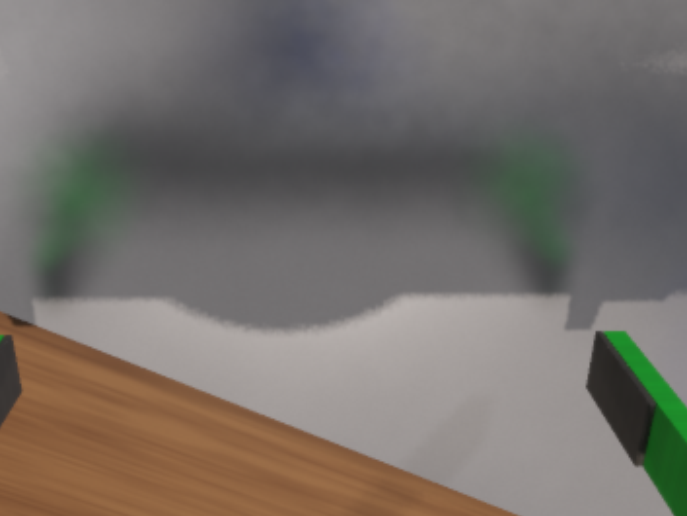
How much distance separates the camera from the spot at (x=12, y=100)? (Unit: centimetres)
10.6
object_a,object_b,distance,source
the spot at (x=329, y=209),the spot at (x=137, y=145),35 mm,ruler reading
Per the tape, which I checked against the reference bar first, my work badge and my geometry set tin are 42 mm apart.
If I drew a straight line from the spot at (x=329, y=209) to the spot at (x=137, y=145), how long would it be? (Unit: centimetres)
3.5
